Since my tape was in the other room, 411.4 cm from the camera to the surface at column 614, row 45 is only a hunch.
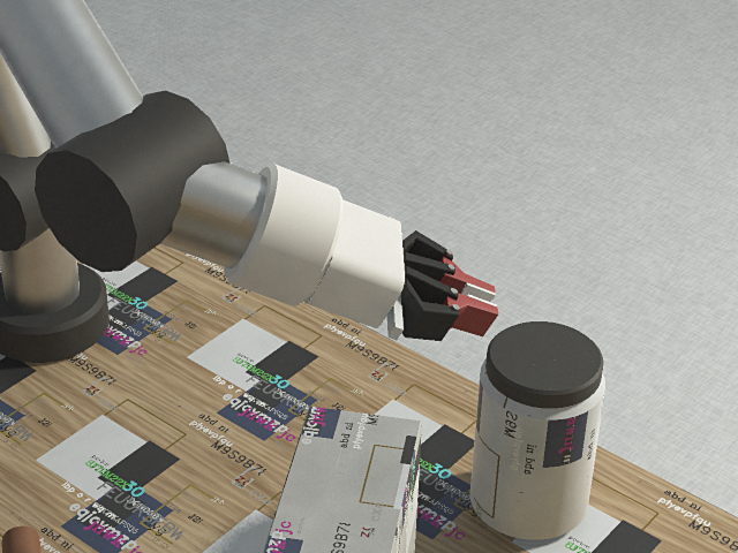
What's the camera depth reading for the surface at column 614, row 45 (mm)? 3147
